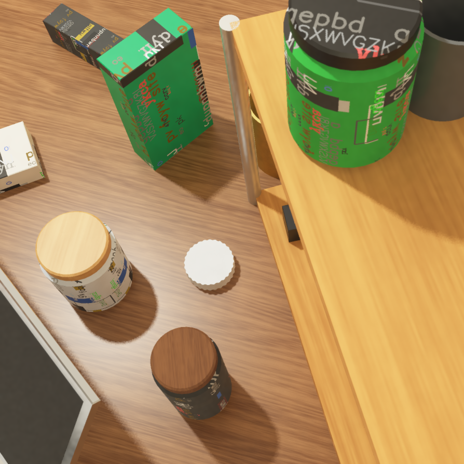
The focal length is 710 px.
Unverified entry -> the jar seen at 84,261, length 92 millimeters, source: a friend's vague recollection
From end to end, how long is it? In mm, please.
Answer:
around 116 millimeters
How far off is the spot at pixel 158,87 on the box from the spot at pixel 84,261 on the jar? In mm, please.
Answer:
That's roughly 202 millimeters.
